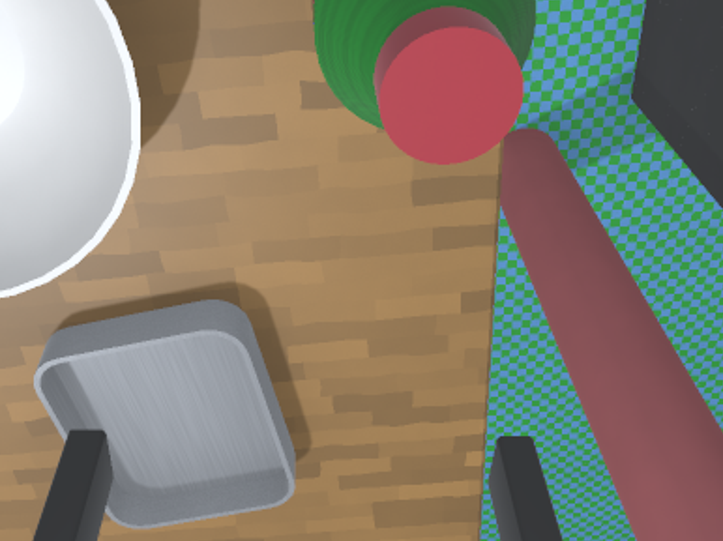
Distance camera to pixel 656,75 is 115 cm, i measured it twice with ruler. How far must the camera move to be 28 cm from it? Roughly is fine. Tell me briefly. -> Going by the figure you gave, it's 87 cm.
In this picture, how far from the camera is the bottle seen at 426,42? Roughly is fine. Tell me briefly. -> That's 20 cm.
